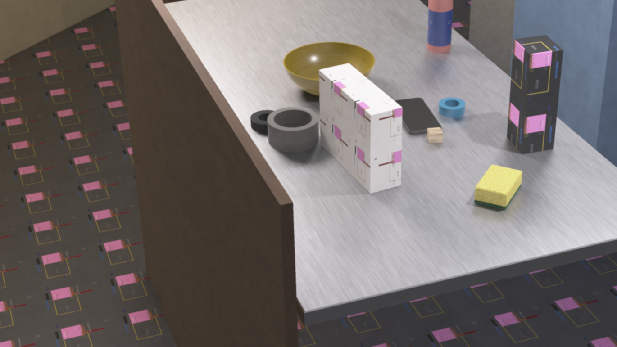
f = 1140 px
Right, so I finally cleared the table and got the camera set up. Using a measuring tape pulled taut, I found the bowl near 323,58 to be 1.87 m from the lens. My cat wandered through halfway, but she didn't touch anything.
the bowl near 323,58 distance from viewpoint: 1.87 m
